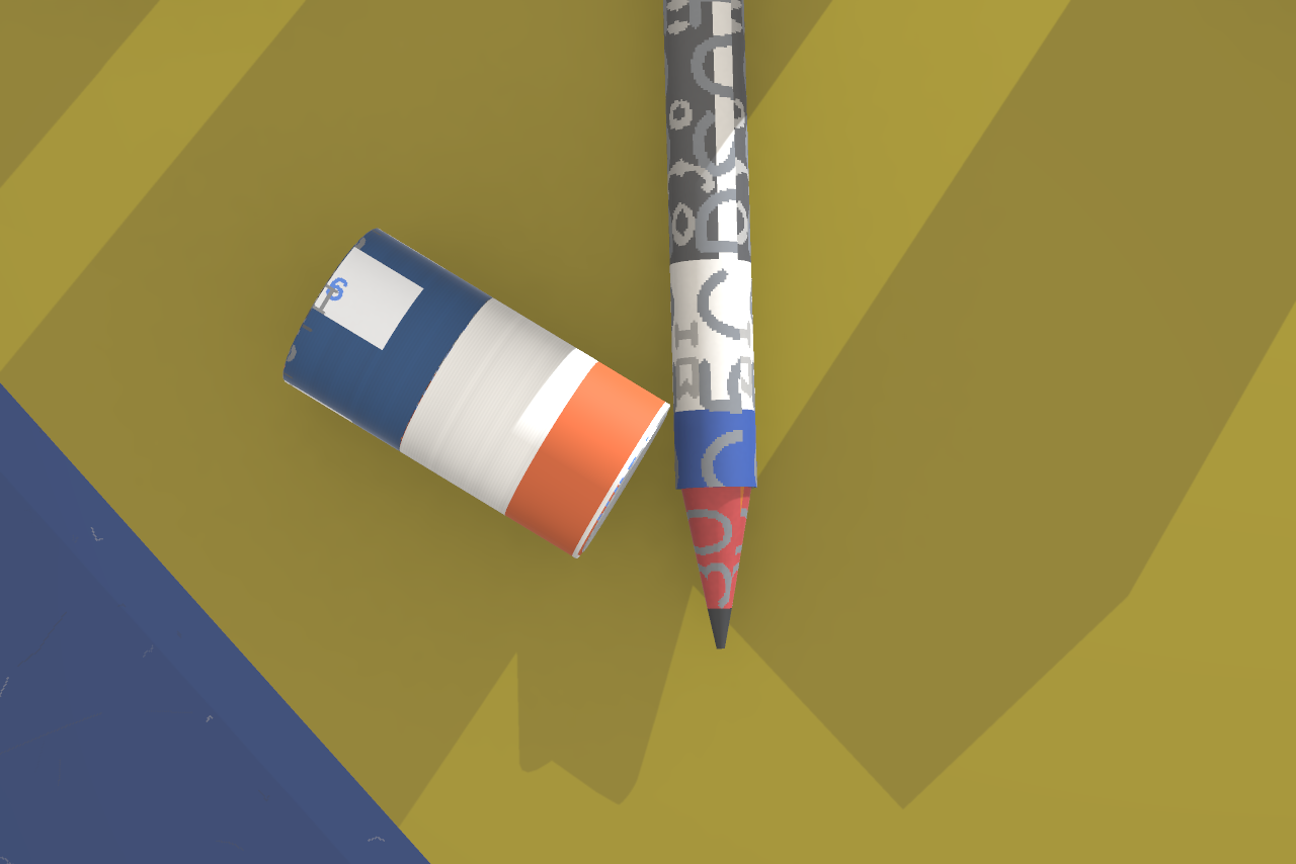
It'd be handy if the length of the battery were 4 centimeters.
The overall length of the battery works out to 5 centimeters.
